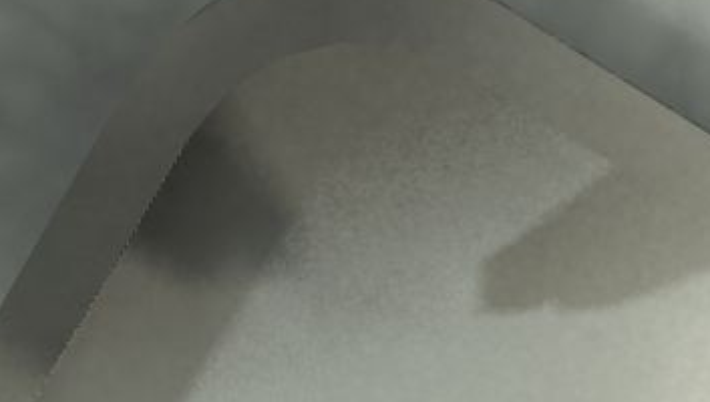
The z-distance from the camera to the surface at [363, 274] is 11.7cm.
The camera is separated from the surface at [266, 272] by 11.7cm.
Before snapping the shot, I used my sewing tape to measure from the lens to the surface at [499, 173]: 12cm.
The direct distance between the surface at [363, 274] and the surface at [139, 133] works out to 3.8cm.
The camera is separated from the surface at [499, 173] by 12cm.
